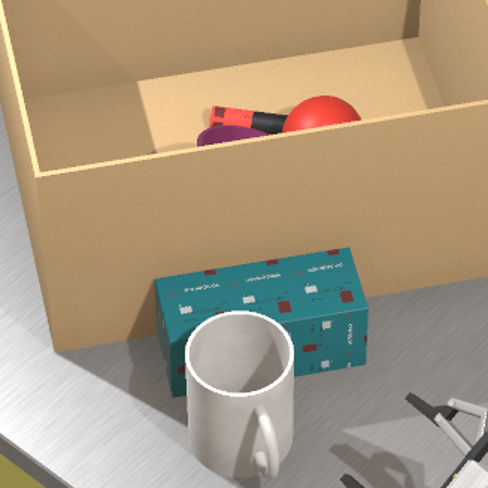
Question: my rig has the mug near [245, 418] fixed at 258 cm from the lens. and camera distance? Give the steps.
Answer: Depth ≈ 258.0 cm, as given
Answer: 258.0 cm
